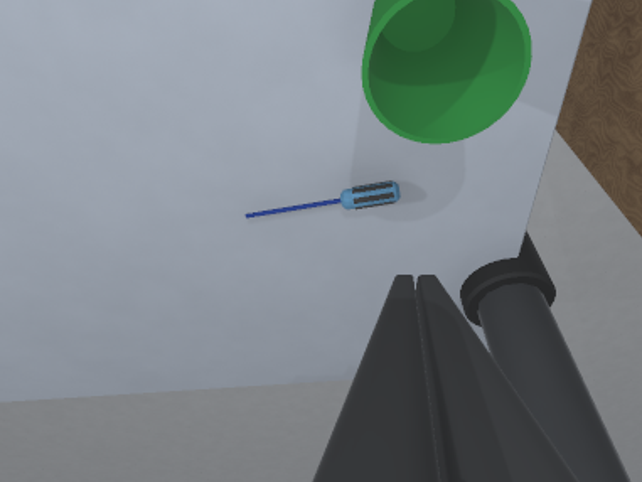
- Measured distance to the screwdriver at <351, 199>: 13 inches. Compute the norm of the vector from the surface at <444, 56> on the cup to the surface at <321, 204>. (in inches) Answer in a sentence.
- I get 5.9 inches.
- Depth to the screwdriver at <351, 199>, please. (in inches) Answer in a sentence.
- The depth is 13 inches.
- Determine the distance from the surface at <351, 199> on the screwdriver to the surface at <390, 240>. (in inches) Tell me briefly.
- 2.9 inches
